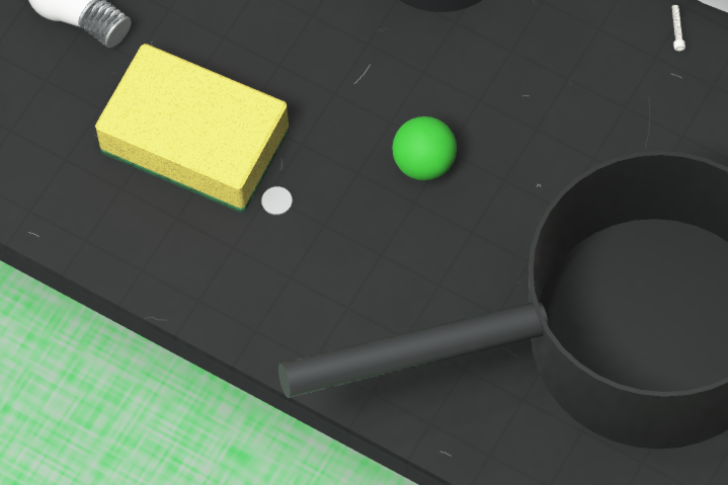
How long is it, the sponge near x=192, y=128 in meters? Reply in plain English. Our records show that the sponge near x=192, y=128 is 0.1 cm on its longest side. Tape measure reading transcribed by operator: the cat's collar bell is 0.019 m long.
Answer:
Roughly 0.1 m. The 0.1 cm figure must have the wrong number or unit.
